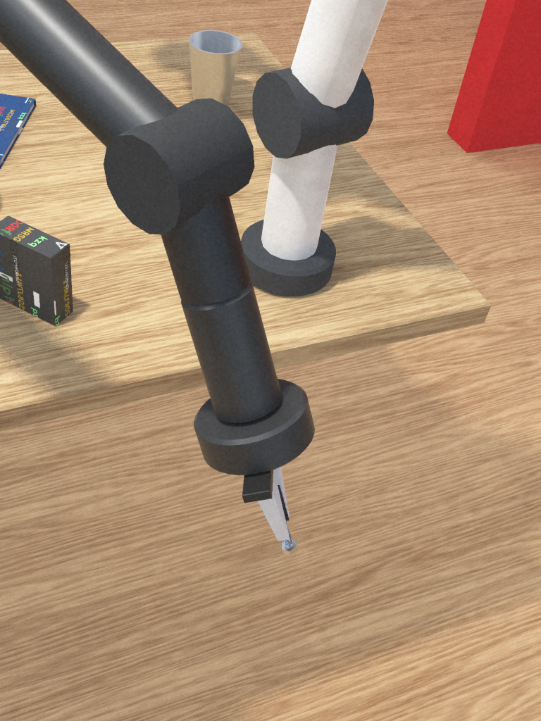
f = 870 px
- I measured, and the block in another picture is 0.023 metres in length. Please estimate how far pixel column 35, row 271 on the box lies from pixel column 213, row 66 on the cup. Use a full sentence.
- As the crow flies, pixel column 35, row 271 on the box to pixel column 213, row 66 on the cup is 0.465 metres.
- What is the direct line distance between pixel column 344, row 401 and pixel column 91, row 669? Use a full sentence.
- Going straight from pixel column 344, row 401 to pixel column 91, row 669 covers 0.815 metres.
